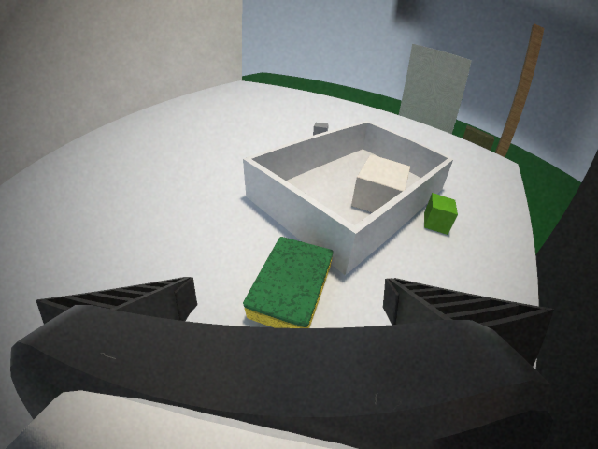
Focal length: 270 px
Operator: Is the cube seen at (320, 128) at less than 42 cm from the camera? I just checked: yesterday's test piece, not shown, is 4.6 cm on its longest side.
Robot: No
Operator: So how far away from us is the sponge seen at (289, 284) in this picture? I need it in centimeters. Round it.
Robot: About 22 cm
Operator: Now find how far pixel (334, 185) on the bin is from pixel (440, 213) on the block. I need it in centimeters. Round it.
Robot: About 16 cm
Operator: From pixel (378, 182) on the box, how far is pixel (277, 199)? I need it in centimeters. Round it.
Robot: About 12 cm
